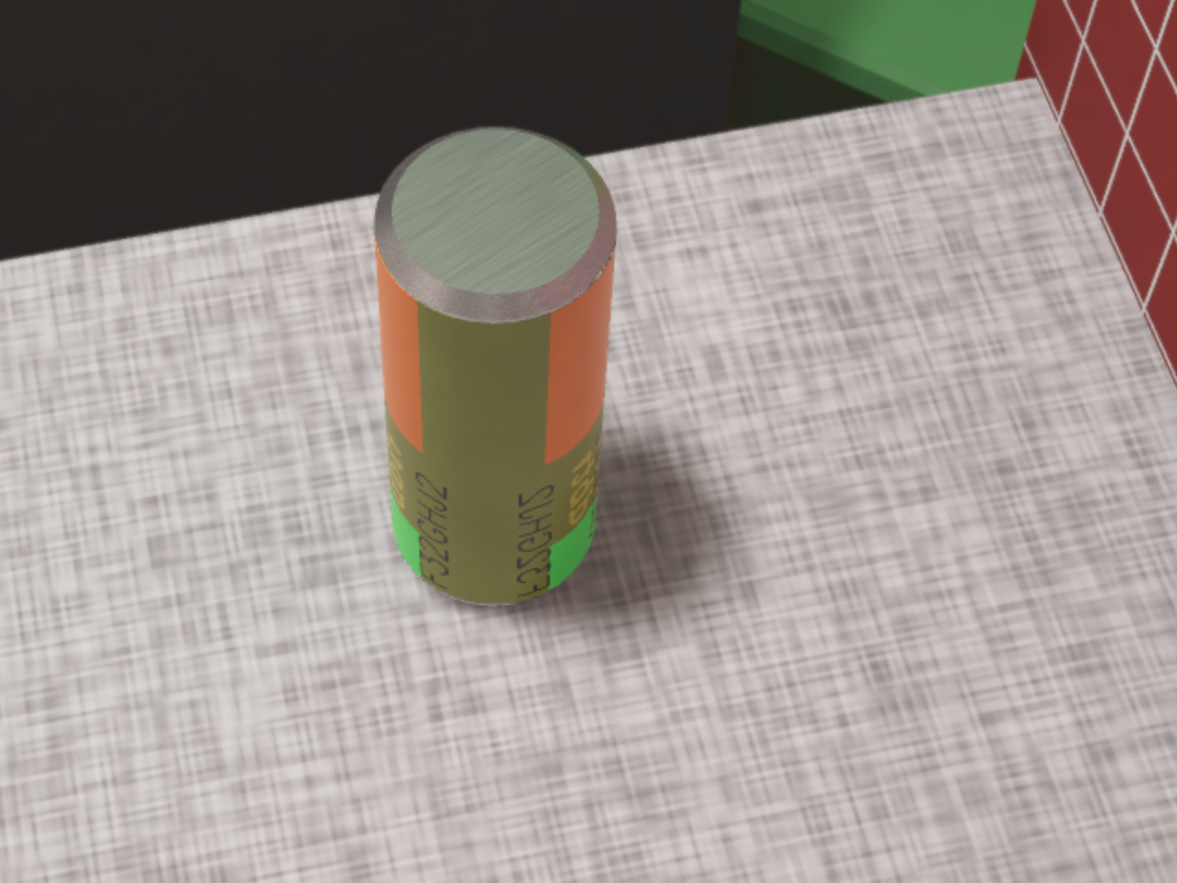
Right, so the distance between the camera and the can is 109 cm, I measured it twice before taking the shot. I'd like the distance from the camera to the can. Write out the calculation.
Depth ≈ 109.0 cm (your figure)
There's nothing to calculate: the depth is 109.0 cm.
